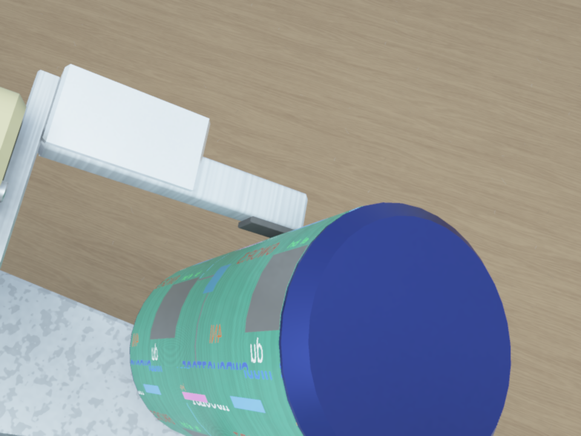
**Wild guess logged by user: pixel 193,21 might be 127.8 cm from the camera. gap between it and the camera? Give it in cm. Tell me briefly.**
Approximately 142.5 cm.

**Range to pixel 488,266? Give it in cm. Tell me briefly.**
About 113.7 cm.

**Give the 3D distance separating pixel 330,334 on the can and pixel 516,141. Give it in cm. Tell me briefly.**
123.5 cm

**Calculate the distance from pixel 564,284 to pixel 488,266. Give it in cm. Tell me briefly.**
Straight line: 13.8 cm.

